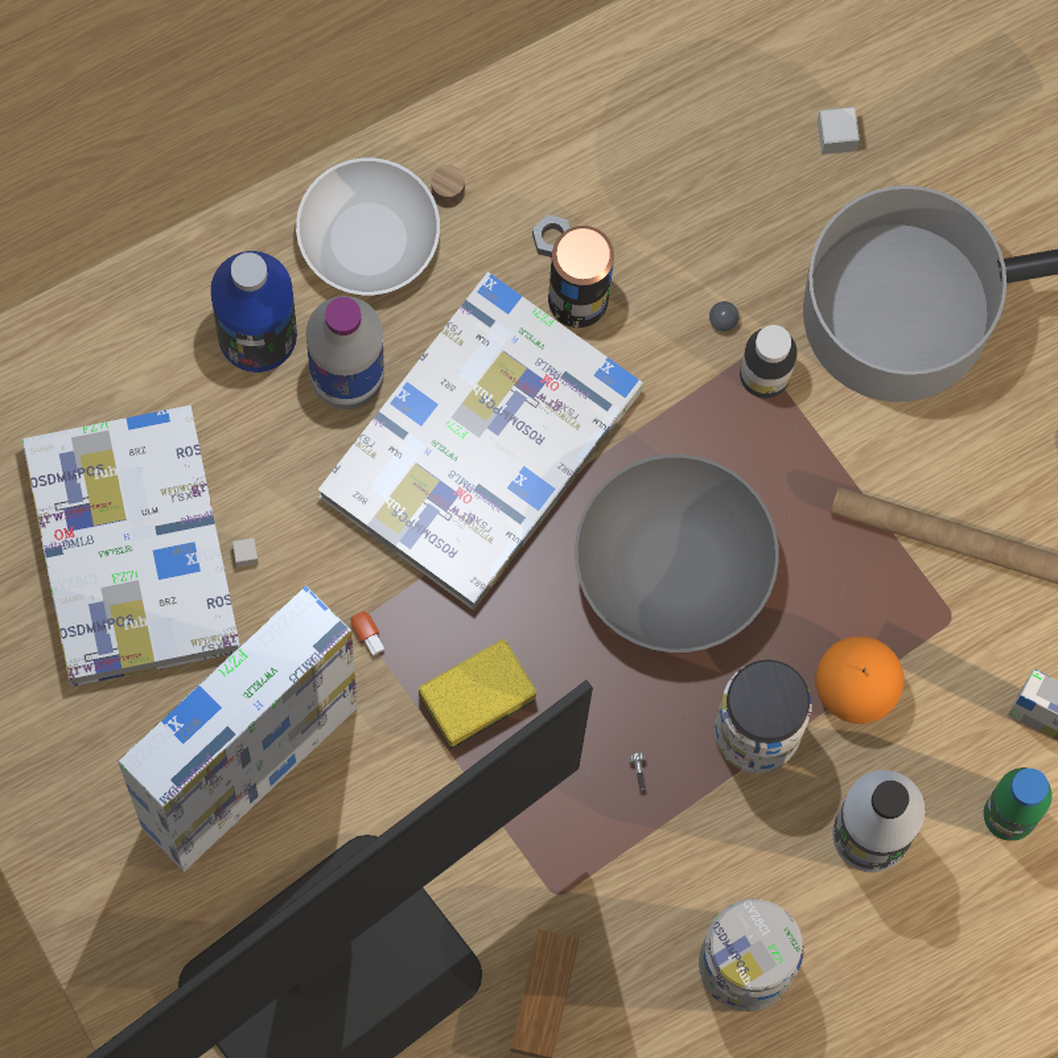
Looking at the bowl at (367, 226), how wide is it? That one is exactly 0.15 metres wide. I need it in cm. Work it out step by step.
True size = 15.0 cm (given)
So the width is 15.0 cm.
